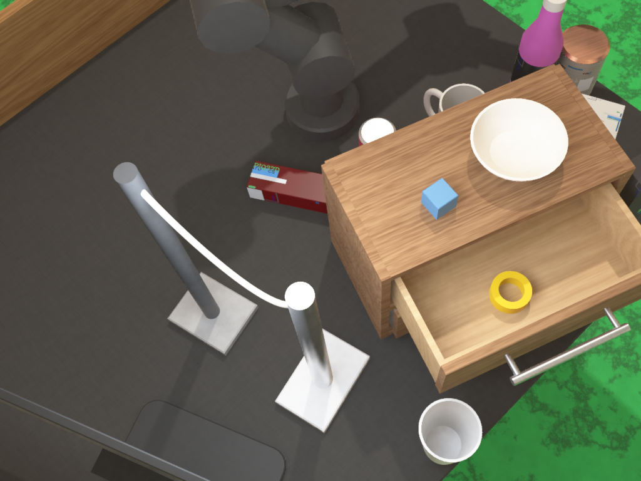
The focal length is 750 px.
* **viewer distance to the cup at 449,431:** 100 cm.
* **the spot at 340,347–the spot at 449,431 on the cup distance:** 18.5 cm.
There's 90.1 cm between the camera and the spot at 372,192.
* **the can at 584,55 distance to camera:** 110.4 cm.
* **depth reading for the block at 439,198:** 85.8 cm.
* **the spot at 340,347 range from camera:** 104.6 cm.
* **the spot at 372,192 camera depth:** 90.1 cm.
